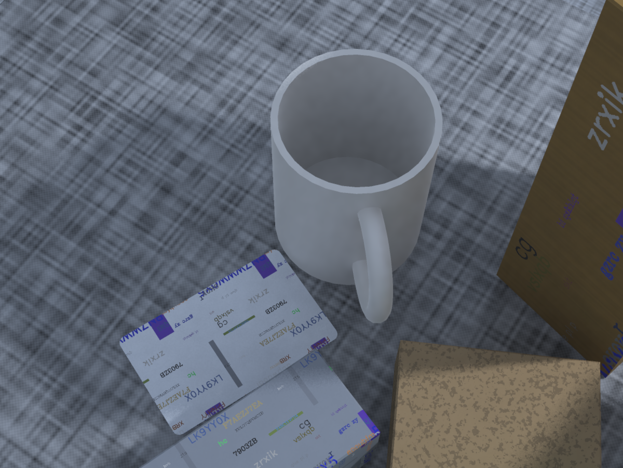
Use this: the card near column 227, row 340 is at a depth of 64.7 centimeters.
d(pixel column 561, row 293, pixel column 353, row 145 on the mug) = 17 centimeters
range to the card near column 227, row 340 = 64.7 centimeters
